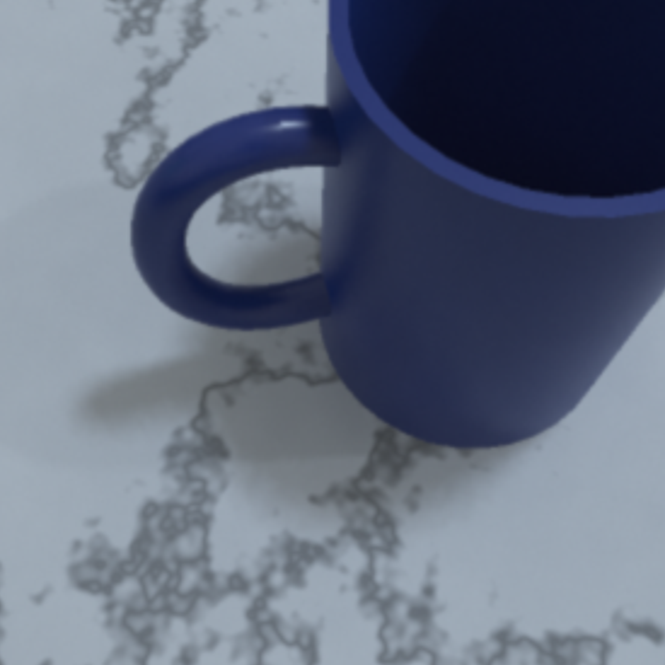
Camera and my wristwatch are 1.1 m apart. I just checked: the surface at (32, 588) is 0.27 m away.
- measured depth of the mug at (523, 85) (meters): 0.272
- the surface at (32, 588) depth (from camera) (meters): 0.27
